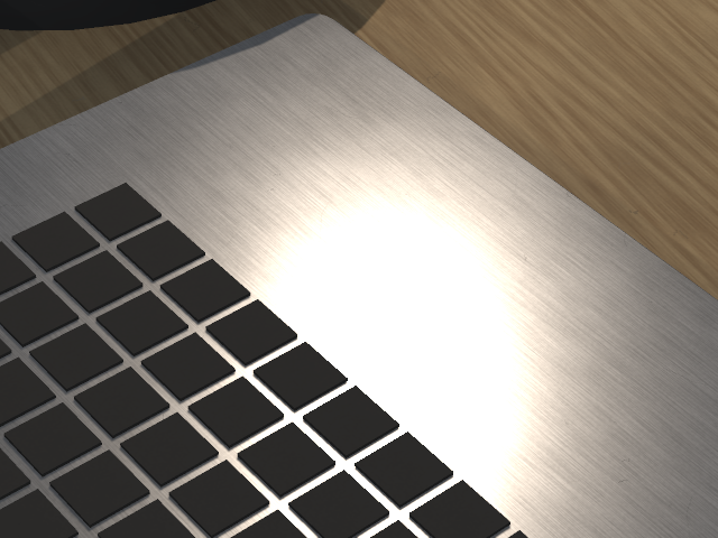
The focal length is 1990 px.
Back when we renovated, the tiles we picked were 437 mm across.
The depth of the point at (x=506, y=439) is 460 mm.
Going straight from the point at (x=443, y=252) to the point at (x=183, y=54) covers 124 mm.
